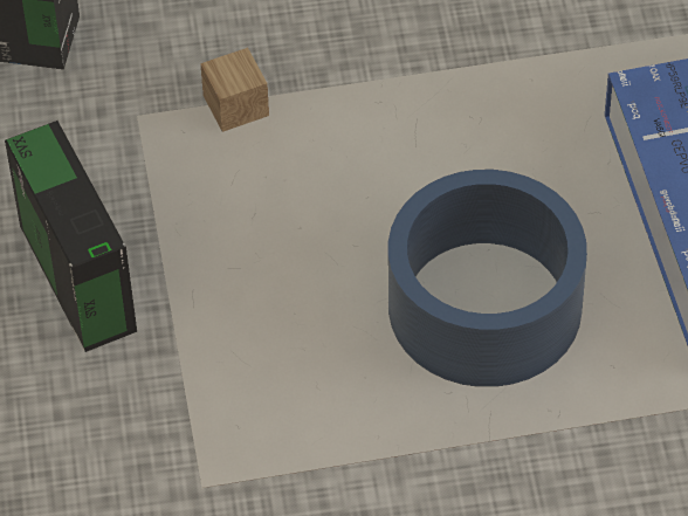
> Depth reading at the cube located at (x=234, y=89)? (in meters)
About 1.42 meters
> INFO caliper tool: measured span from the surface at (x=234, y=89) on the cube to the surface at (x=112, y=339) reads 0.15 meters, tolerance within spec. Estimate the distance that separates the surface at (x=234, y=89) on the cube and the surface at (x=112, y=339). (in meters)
0.15 meters
